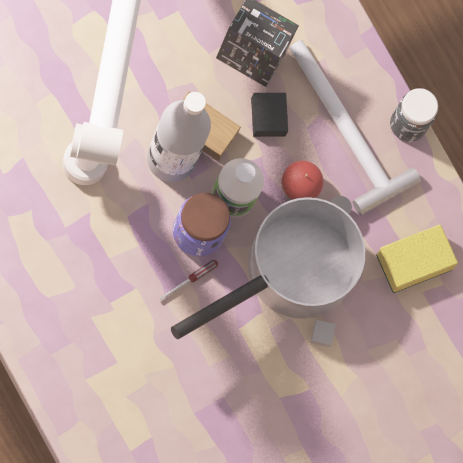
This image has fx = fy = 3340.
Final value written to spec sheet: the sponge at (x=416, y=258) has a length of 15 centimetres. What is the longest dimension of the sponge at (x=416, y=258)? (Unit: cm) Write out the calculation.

True size ≈ 15.0 cm (as stated)
Answer: 15.0 cm
